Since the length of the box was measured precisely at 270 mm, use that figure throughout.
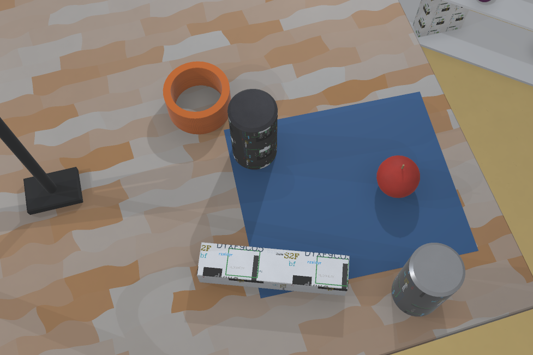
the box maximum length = 270 mm
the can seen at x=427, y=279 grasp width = 83 mm
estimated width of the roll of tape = 130 mm
